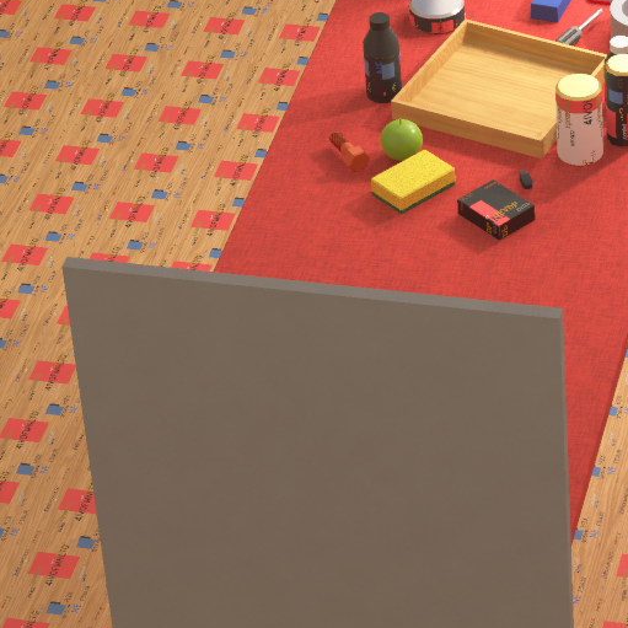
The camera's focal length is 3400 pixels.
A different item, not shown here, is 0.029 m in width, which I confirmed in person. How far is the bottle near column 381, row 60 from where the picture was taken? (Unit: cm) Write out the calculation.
Real span ≈ 5.2 cm
Edges: (364, 58), (399, 56)
Span in the image = √((399 - 364)² + (58 - 56)²) = 35 px
Distance = focal length × real span / span in the image = 3400 × 5.2 / 35 = 505.1 cm
